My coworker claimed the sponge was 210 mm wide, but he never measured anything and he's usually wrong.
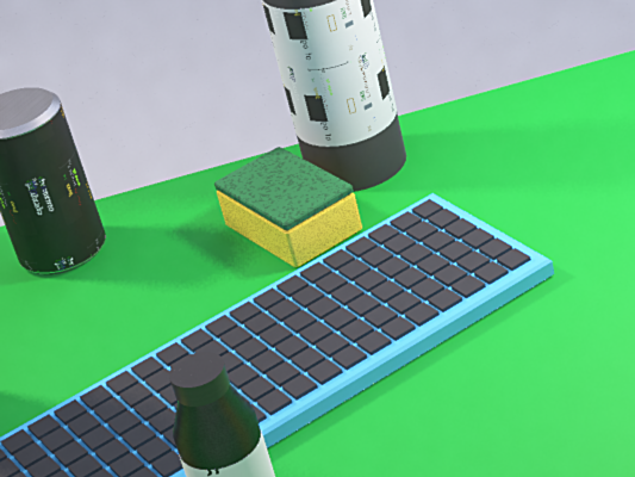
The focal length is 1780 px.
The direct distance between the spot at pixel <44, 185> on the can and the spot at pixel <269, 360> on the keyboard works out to 235 mm.
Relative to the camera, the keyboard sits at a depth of 1121 mm.
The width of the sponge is 81 mm.
